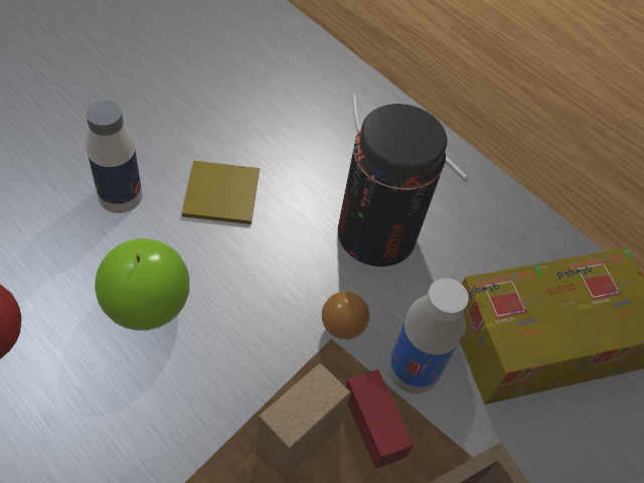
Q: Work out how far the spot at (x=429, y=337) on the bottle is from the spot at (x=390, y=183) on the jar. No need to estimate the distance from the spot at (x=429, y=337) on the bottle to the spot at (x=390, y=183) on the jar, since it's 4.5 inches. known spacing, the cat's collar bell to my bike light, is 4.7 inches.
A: From what you told me, 4.5 inches.
